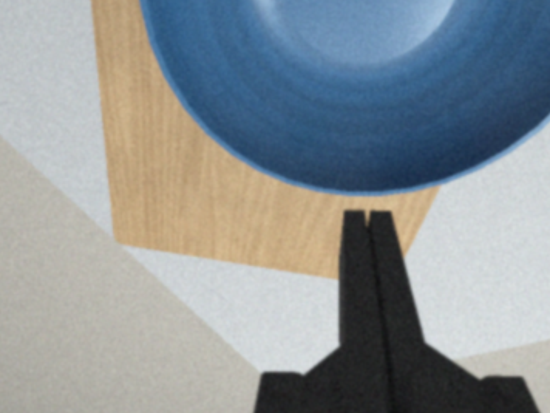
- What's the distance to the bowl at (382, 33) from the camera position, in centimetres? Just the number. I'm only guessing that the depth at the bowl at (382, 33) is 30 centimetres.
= 24
